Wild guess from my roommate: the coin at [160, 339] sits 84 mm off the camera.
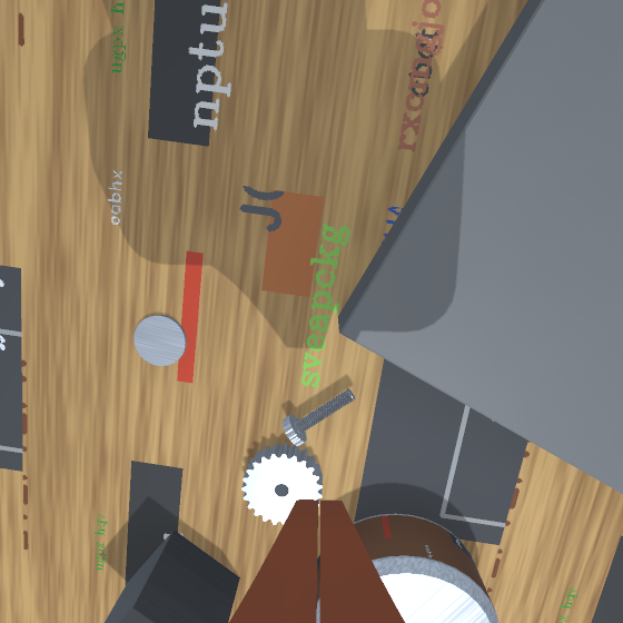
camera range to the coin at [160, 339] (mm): 186
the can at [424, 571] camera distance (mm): 167
